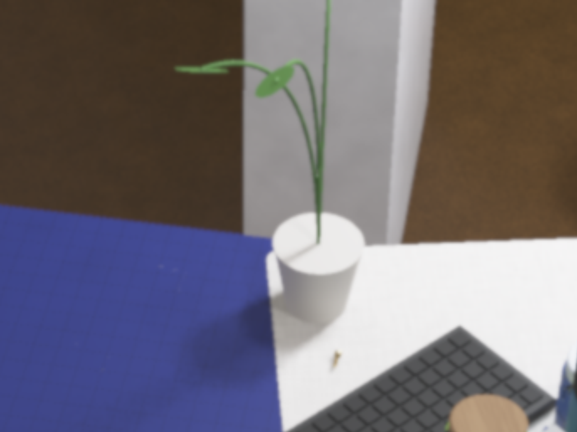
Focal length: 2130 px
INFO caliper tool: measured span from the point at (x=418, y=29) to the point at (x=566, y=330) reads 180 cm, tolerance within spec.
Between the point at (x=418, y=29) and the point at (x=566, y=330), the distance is 180 cm.
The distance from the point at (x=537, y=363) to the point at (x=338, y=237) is 30 cm.
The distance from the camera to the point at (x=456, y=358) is 268 cm.
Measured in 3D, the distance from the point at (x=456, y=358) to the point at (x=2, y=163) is 248 cm.
